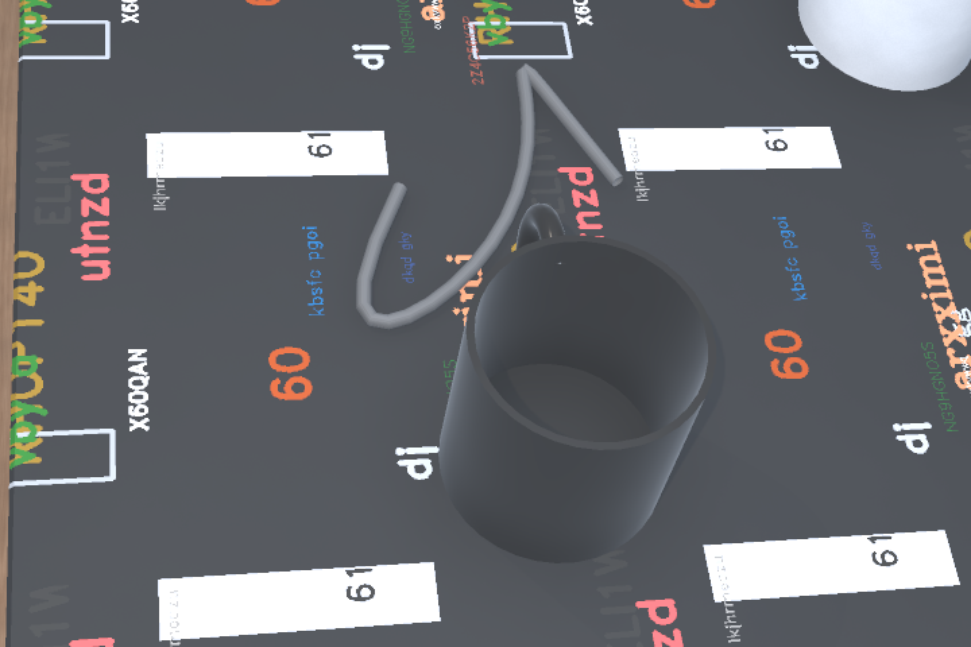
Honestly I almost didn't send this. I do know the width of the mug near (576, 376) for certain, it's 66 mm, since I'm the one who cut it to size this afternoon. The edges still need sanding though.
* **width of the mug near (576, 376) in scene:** 66 mm
